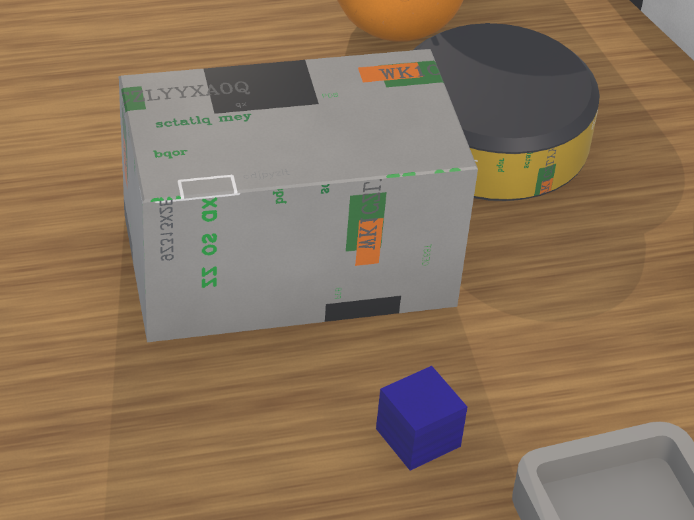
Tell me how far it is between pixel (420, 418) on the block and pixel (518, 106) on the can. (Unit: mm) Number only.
167
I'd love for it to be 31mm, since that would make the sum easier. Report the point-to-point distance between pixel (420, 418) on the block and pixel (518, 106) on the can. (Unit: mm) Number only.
167
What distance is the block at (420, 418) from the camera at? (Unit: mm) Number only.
614
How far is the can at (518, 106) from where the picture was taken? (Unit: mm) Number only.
721
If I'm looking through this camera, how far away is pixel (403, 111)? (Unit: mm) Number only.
653
